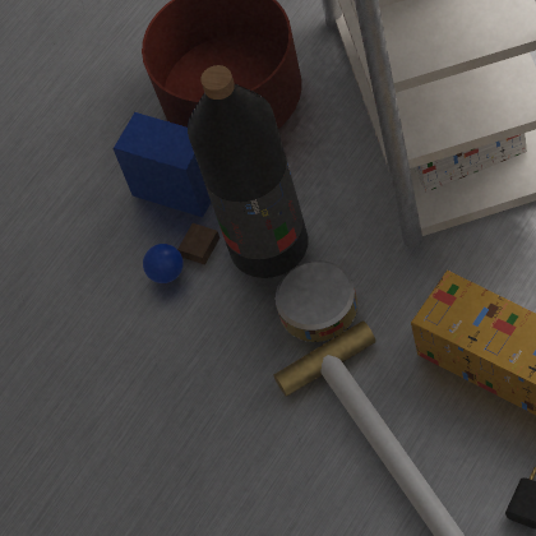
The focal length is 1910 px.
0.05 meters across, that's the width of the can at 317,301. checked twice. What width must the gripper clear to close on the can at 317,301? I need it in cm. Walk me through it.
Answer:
True span ≈ 5.0 cm (from the question)
No estimate is needed, so the answer is 5.0 cm.
